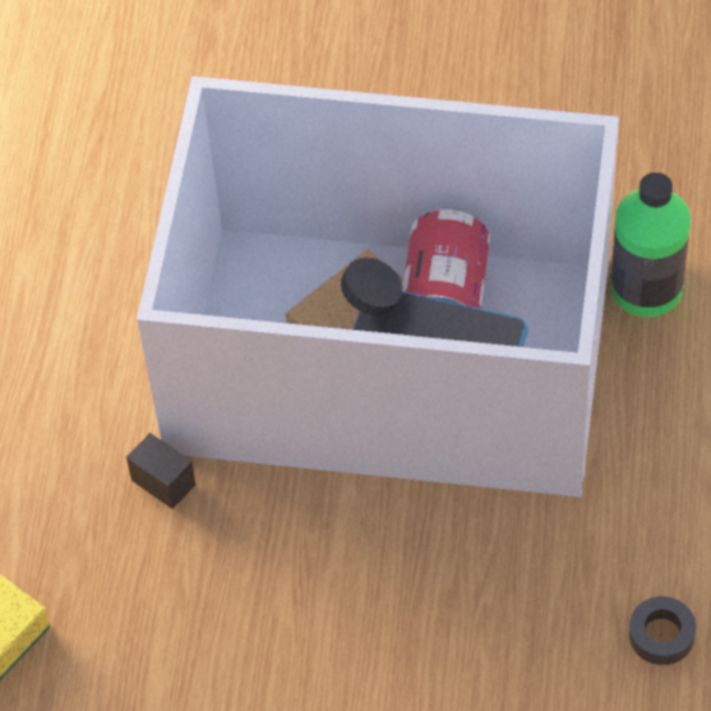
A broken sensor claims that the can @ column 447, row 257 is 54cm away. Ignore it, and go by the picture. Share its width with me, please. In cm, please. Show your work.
Depth ≈ 242.2 cm
Endpoints: (409, 249), (487, 262)
Apparent size = √((487 − 409)² + (262 − 249)²) = 79 px
Focal length ≈ 2650 px
Physical size = depth × apparent size ÷ focal length = 242.2 × 79 ÷ 2650 = 7.2 cm
